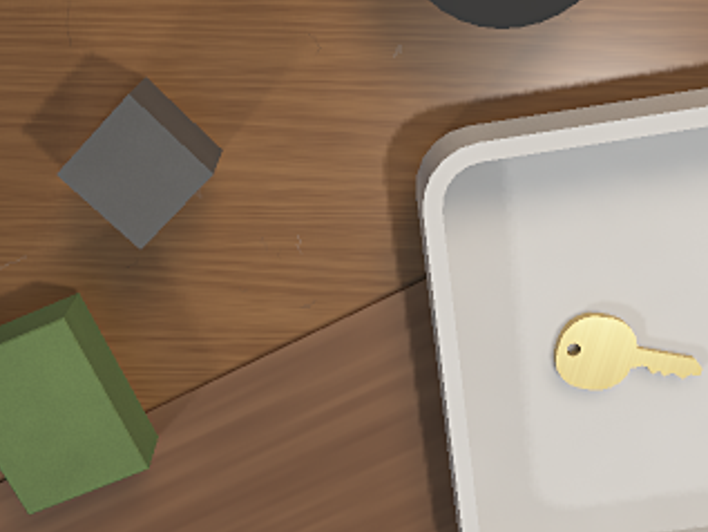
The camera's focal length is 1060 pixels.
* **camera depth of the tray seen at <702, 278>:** 12 in.
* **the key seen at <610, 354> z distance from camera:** 12 in.
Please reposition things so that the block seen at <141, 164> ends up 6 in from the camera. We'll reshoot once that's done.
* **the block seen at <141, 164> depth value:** 10 in.
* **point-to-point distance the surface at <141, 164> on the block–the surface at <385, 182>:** 3 in.
